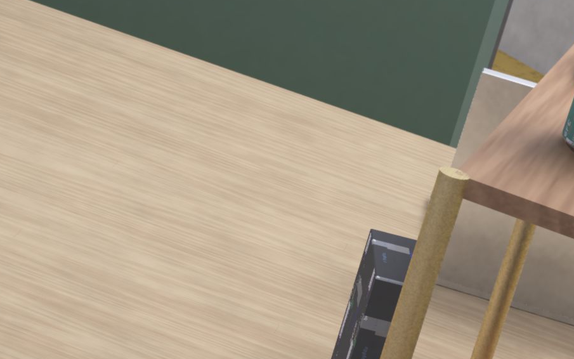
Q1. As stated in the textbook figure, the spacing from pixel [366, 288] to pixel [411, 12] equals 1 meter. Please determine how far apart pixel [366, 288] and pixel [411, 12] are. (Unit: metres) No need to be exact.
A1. The answer is 1 meter.

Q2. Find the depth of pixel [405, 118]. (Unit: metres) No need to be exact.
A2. It's 2 meters away.

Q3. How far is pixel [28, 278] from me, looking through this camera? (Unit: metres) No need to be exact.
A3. Depth: 1.3 meters.

